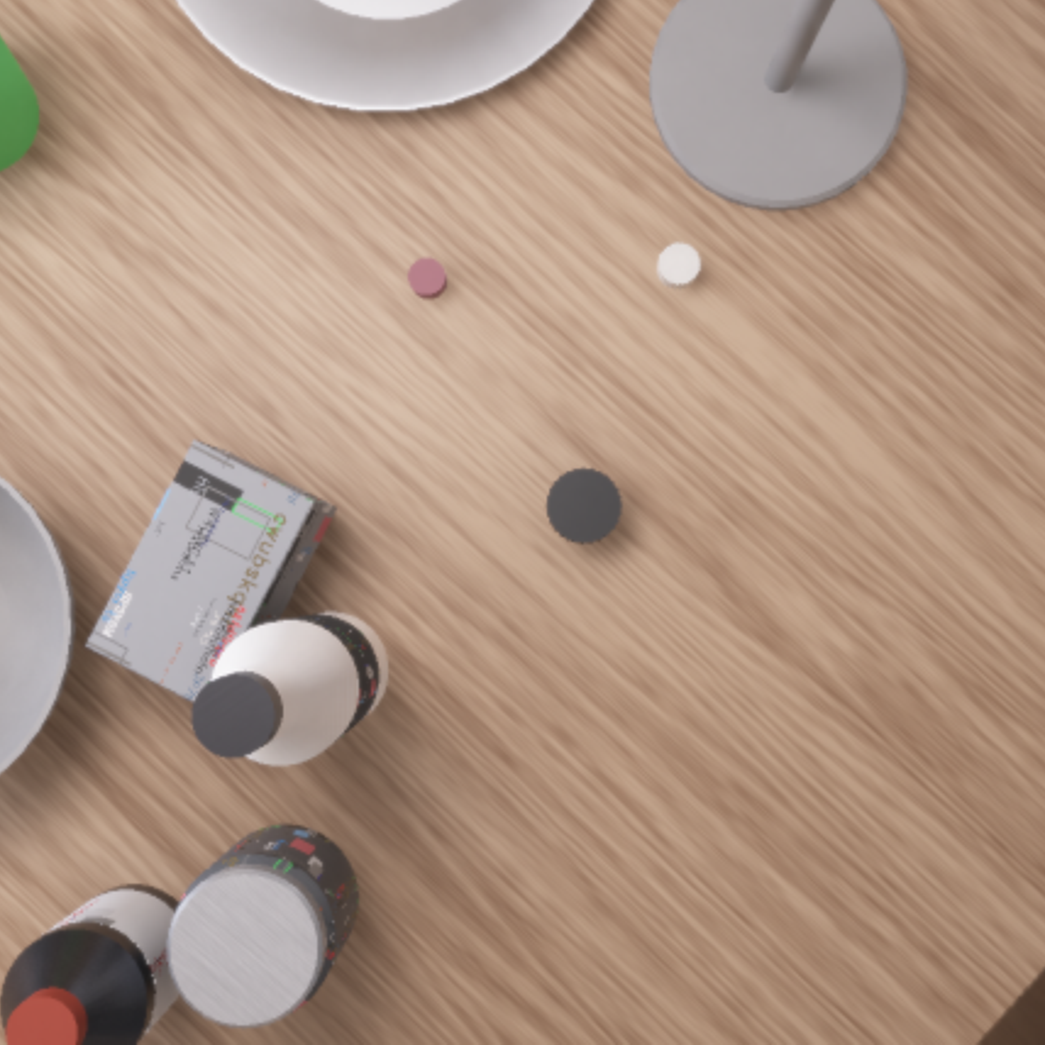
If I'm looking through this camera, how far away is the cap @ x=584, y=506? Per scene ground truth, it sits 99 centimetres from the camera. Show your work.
Depth ≈ 99.0 cm (given)
So the depth is 99.0 cm.
